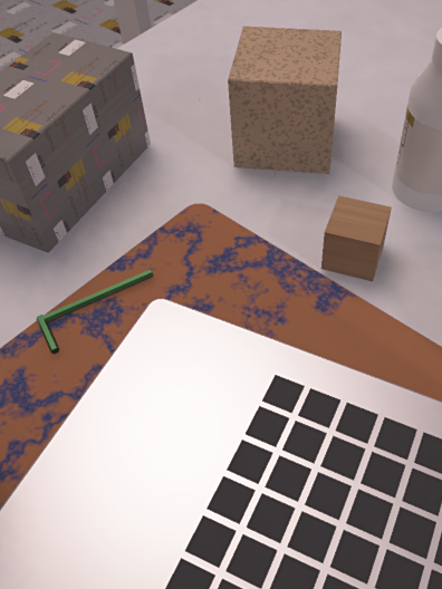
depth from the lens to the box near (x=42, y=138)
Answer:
13.4 inches
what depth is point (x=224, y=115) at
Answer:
18.1 inches
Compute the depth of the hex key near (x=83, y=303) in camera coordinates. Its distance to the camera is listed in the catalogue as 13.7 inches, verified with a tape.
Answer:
13.7 inches
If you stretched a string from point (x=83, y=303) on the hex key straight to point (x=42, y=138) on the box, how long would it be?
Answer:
3.7 inches
